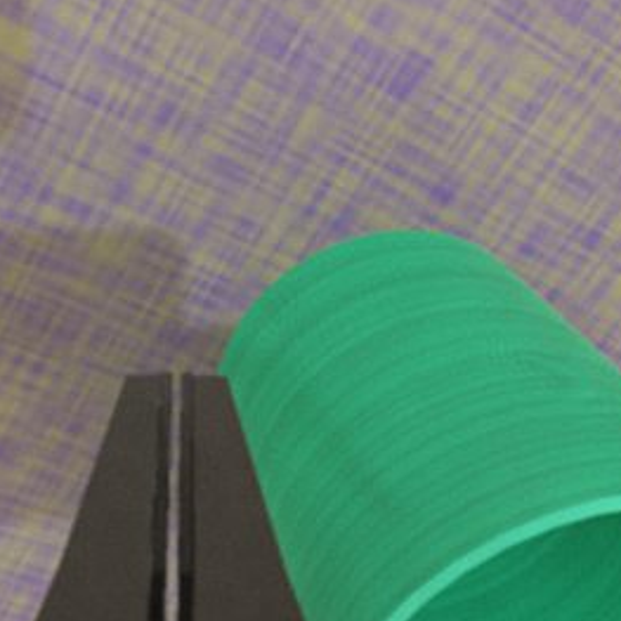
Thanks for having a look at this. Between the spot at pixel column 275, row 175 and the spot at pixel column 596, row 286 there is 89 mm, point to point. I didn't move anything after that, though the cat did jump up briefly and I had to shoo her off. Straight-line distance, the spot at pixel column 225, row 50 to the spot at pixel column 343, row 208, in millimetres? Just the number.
45
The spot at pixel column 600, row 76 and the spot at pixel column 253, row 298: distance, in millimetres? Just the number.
90
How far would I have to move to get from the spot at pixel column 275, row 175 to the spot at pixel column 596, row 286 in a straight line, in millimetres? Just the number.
89
